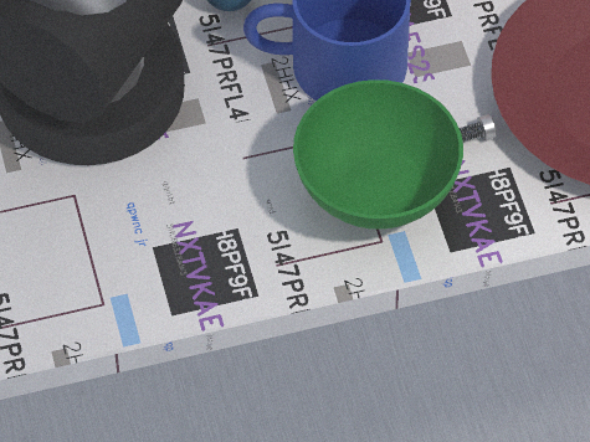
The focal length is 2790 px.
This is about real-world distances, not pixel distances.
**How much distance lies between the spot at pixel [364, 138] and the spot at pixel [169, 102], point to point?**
About 0.15 m apart.

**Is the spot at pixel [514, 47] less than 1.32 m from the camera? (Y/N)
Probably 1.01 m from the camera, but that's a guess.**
N

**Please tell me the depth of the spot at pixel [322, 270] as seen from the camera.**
Around 2.01 m.

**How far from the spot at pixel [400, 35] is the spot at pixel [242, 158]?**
Straight line: 0.15 m.

